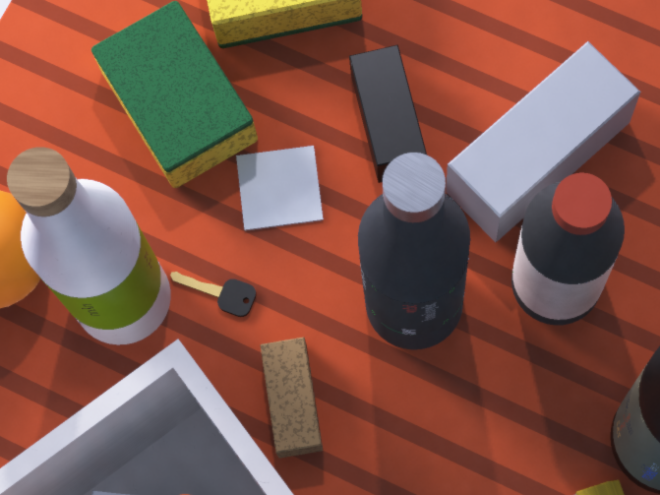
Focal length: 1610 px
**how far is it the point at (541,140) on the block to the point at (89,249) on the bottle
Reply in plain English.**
Straight line: 11.2 in.

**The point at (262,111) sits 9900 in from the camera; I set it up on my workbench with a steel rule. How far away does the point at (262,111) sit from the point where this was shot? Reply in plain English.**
Roughly 40.4 in. The 9900 in figure must have the wrong number or unit.

